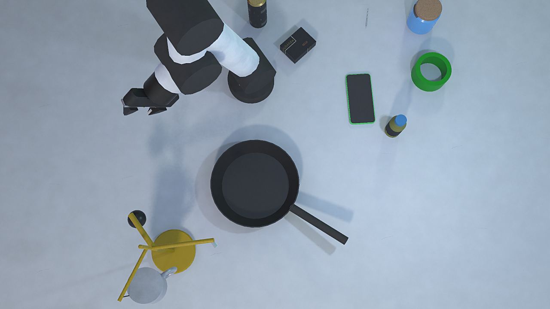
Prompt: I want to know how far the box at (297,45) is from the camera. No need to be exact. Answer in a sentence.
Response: The box at (297,45) sits 56 inches from the camera.

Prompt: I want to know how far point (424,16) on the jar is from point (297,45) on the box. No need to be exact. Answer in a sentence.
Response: The straight-line distance between point (424,16) on the jar and point (297,45) on the box is 14 inches.

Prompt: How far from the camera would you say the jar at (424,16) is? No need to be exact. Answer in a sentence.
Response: Relative to the camera, the jar at (424,16) sits at a depth of 54 inches.

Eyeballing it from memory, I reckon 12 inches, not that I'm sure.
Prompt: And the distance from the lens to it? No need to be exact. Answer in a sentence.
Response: Along the camera's viewing axis, the jar at (424,16) is 54 inches out.

